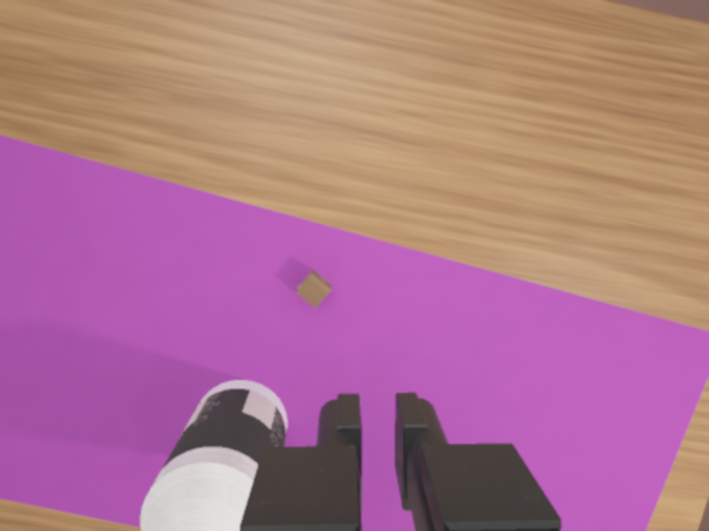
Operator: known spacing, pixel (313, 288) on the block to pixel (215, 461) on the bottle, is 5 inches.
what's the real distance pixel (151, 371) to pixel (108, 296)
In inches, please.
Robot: approx. 2.4 inches
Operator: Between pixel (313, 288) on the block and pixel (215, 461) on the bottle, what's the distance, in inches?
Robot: 5 inches
